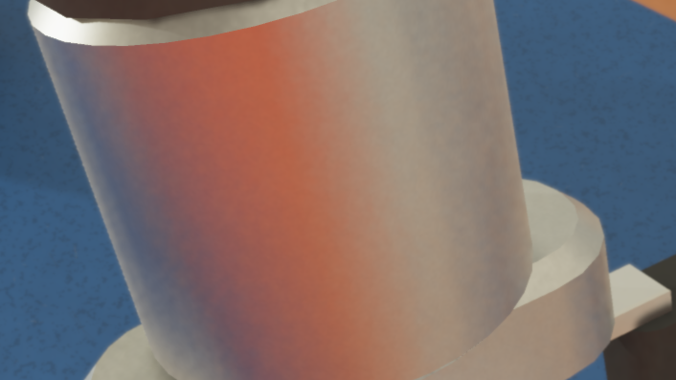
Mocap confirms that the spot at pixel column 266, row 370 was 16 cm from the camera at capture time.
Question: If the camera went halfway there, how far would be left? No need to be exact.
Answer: That comes to 8 cm.

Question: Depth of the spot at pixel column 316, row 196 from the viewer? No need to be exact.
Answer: Depth: 15 cm.

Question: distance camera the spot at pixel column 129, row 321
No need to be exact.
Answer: 48 cm from the camera.

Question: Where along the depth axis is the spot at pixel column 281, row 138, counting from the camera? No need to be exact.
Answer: 14 cm from the camera.

